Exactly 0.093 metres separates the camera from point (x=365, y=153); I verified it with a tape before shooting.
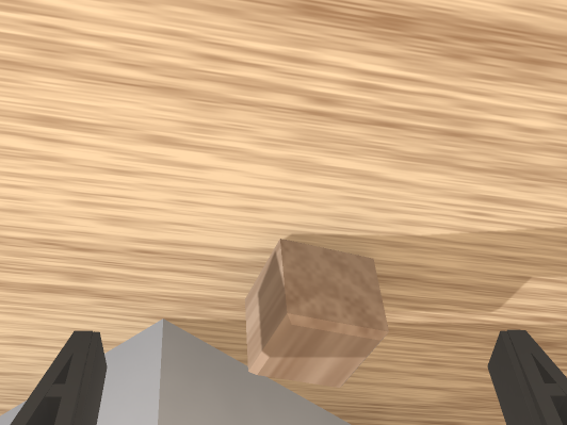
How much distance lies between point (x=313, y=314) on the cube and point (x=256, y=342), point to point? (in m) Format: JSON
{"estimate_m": 0.012}
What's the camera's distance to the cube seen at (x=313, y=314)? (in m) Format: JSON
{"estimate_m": 0.095}
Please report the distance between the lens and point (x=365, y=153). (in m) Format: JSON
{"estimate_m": 0.093}
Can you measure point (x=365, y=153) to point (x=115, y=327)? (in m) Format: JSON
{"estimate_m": 0.054}
